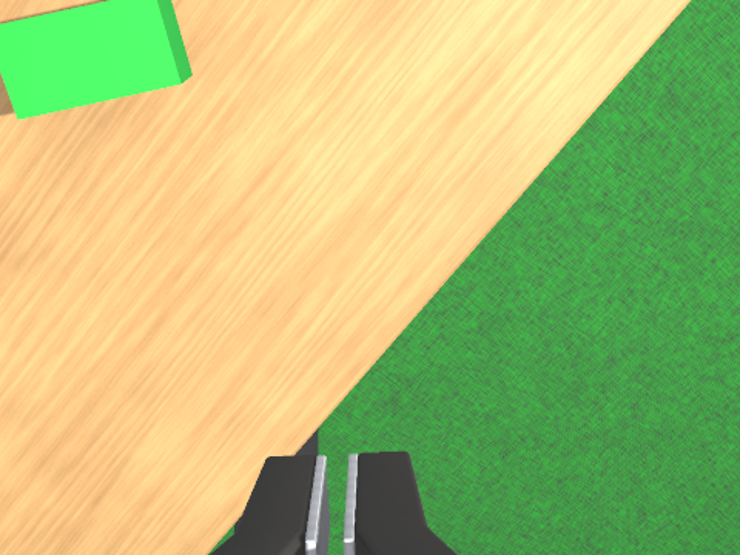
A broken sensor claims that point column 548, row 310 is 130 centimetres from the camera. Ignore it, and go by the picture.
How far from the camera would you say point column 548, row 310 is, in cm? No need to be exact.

109 centimetres

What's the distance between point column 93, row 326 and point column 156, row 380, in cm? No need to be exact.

4 centimetres

